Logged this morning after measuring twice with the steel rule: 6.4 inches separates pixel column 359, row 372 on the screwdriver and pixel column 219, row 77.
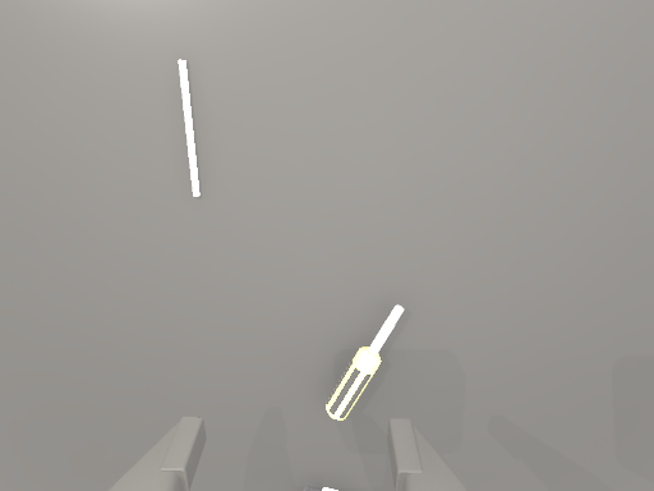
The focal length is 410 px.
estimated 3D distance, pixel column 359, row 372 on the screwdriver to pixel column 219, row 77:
6.4 inches.
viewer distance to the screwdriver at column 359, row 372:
8.7 inches.
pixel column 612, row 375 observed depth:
9.3 inches.
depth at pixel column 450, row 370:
9.3 inches.
